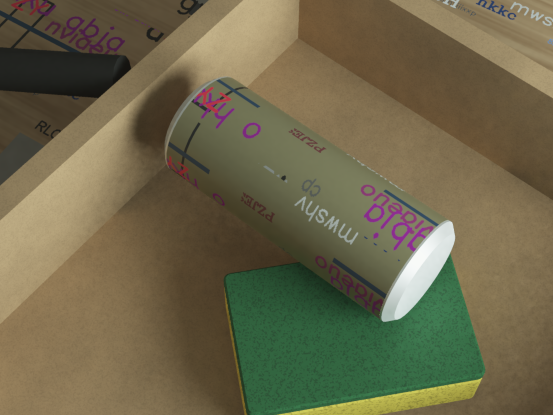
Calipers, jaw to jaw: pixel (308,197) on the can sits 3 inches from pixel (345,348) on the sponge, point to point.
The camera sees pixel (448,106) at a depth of 23 inches.
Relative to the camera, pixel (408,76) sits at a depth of 23 inches.
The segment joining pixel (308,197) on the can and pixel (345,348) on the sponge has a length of 3 inches.
